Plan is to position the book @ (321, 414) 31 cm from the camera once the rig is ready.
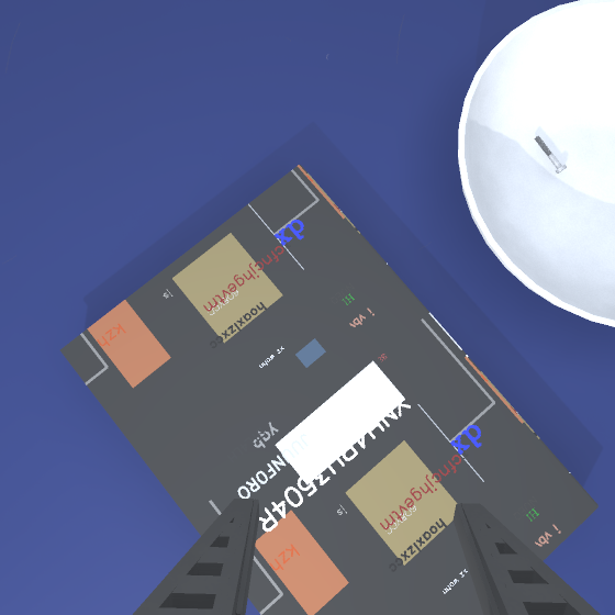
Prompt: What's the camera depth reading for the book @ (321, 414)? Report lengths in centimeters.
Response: 22.3 cm

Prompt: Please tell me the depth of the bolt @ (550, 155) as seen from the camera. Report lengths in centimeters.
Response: 25.5 cm

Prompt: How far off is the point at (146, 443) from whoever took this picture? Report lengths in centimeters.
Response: 22 cm

